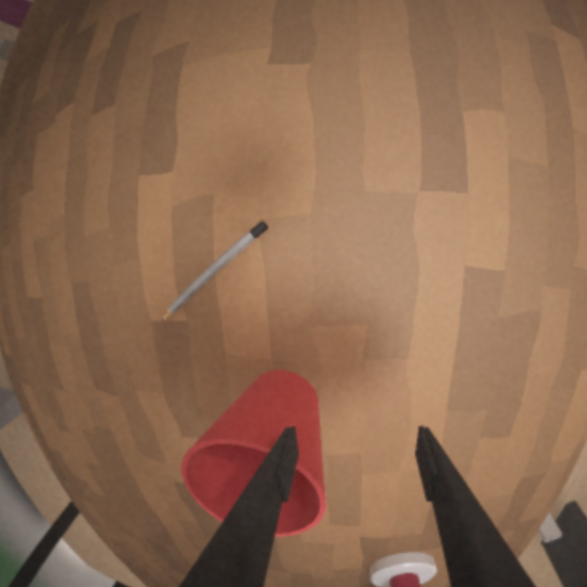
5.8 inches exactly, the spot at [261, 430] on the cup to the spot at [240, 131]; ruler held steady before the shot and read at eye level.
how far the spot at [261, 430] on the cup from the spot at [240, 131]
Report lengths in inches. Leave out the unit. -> 5.8
